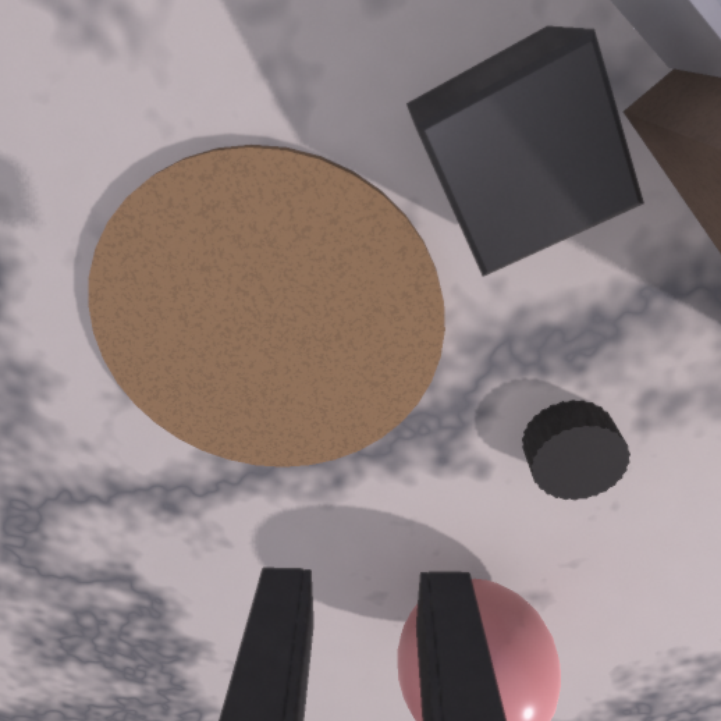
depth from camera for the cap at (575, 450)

7 in.

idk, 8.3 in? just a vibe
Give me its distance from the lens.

7 in.

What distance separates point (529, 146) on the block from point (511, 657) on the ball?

6.1 in.

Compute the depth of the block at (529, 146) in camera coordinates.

4.4 in.

